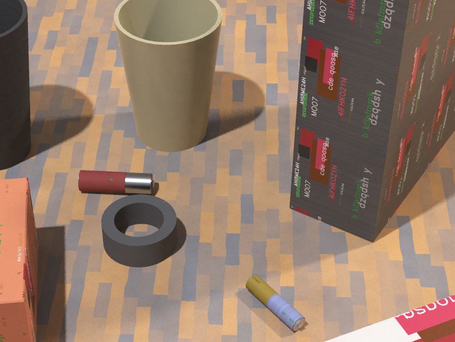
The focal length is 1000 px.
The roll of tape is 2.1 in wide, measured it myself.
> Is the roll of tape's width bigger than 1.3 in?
Yes
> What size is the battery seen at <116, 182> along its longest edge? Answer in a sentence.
The overall length of the battery seen at <116, 182> works out to 2.3 in.
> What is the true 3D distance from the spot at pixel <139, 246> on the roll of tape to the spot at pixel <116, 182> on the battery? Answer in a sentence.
The distance from the spot at pixel <139, 246> on the roll of tape to the spot at pixel <116, 182> on the battery is 3.2 in.
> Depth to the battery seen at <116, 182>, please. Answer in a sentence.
The battery seen at <116, 182> is at a depth of 30.4 in.
